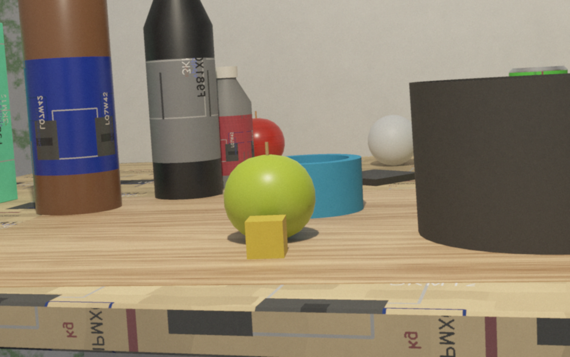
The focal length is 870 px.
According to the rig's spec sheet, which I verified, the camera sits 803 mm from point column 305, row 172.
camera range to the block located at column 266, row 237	730 mm
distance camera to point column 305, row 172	803 mm
